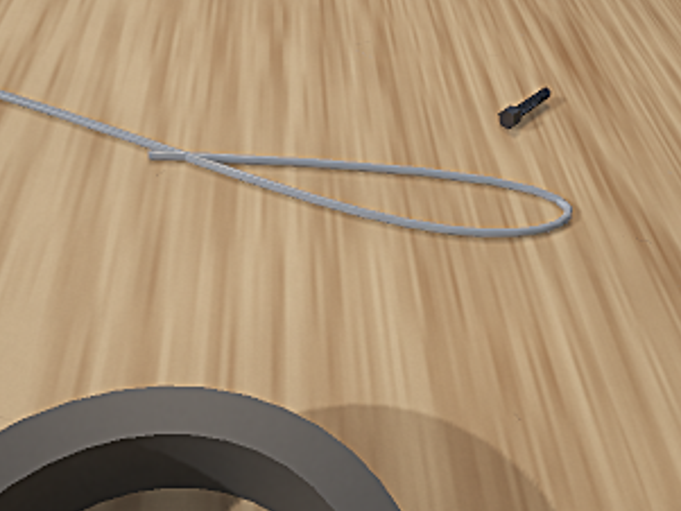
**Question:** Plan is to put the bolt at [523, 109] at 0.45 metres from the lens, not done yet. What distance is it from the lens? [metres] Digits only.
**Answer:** 0.28

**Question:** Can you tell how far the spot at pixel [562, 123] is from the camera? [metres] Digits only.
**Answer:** 0.29

